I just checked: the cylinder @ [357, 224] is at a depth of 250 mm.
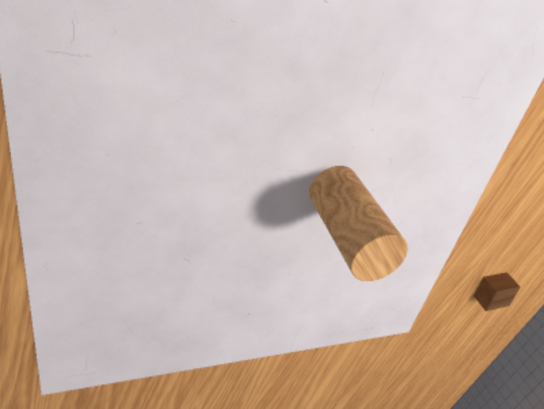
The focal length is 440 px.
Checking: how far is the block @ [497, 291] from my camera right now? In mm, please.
Approximately 423 mm
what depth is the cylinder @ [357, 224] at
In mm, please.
250 mm
